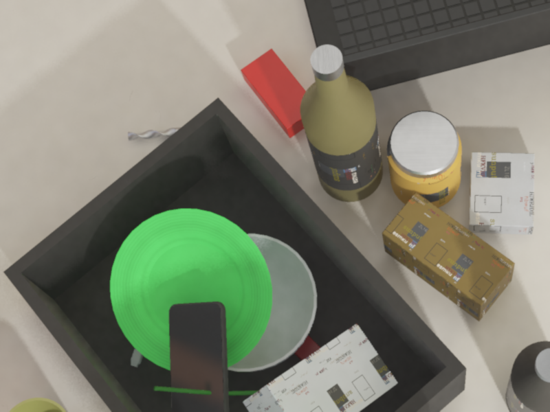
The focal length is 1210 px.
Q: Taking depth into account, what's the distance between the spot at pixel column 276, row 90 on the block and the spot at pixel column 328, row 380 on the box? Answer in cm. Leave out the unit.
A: 38.1
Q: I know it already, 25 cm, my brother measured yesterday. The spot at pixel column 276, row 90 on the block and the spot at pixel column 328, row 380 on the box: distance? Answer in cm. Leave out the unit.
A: 25
